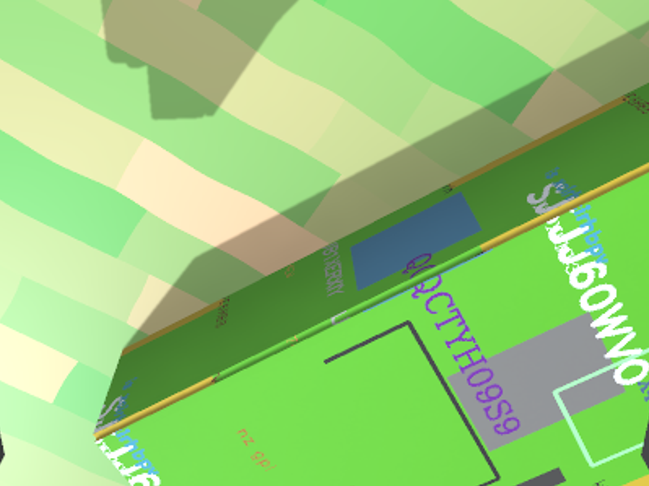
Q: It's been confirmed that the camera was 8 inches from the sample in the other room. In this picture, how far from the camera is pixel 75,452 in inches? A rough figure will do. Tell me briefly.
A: About 7 inches from the camera.
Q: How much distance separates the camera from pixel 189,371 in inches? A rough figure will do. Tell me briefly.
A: Estimated at 5 inches.
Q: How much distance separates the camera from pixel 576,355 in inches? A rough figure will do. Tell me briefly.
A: 5 inches from the camera.
